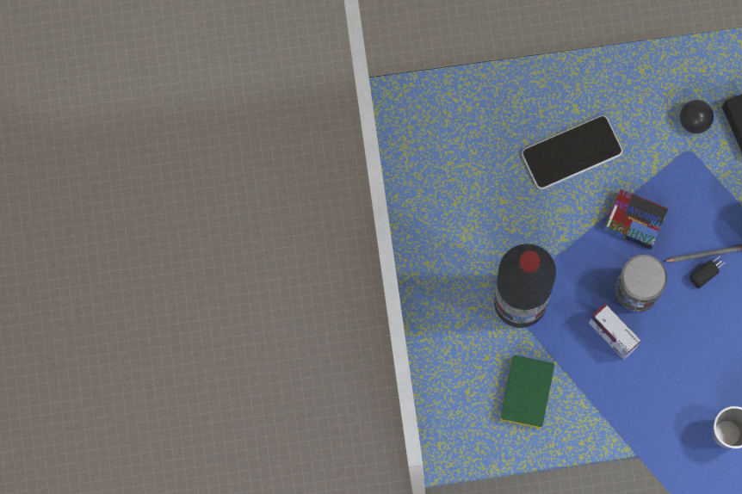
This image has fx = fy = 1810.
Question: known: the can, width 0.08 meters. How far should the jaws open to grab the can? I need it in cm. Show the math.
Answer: True span ≈ 8.0 cm (from the question)
So the width is 8.0 cm.
